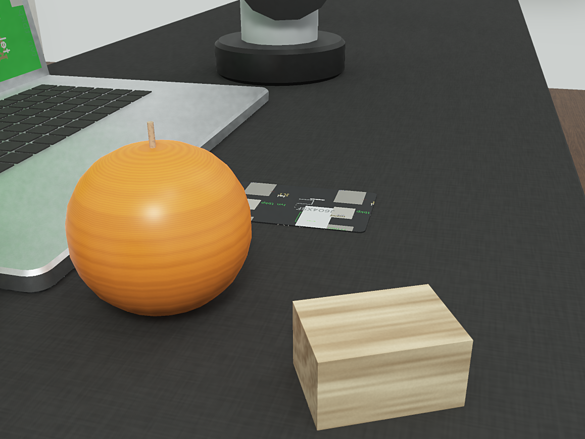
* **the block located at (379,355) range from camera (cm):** 20.1
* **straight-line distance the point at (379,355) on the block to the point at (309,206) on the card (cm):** 17.4
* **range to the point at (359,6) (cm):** 118.3
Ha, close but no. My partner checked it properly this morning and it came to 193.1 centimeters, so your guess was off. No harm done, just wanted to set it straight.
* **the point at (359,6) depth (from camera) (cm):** 193.1
